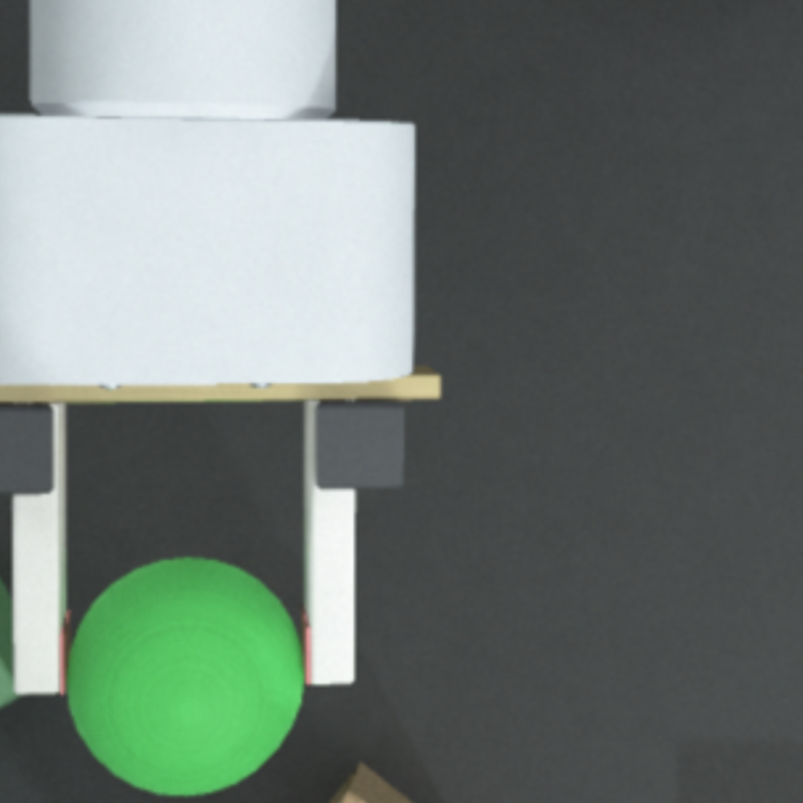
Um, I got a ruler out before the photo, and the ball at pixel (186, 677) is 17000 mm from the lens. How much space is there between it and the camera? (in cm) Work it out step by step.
17000 mm can't be right, so I'll go by the picture.
True size: about 5.5 cm
Endpoints: (67, 676), (302, 676)
Size in the image = 302 - 67 = 235 px
Focal length: about 1870 px
Distance = focal length * true size / size in the image = 1870 * 5.5 / 235 = 43.8 cm
